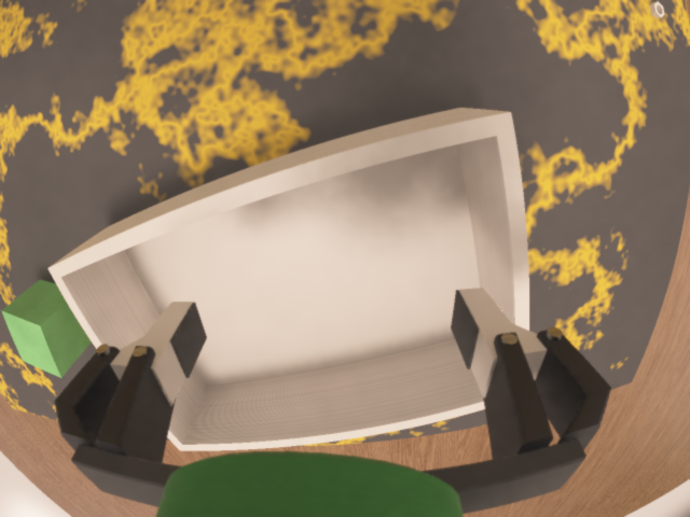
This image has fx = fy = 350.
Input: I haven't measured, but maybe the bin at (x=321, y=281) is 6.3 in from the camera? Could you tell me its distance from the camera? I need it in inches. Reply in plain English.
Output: The bin at (x=321, y=281) sits 7.8 in from the camera.
